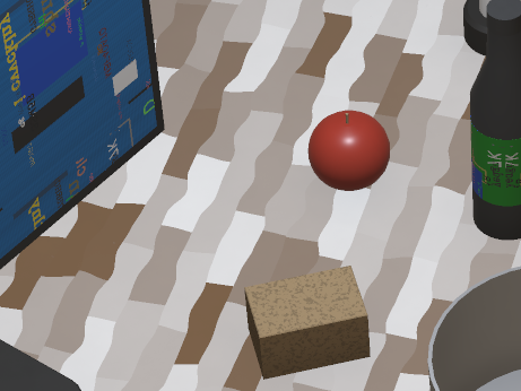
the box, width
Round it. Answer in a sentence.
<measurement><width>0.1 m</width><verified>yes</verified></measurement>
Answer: The width across the box works out to 0.1 m.
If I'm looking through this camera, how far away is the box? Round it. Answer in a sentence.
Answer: The box sits 2.5 m from the camera.
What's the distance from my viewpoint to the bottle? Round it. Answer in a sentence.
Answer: The bottle sits 2.6 m from the camera.
